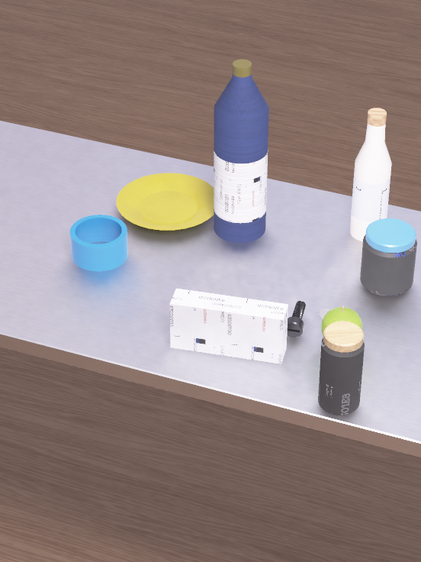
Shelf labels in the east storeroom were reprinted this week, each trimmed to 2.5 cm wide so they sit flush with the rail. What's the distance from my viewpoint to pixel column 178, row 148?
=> Around 425 cm.
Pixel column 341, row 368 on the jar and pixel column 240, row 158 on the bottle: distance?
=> Around 46 cm.
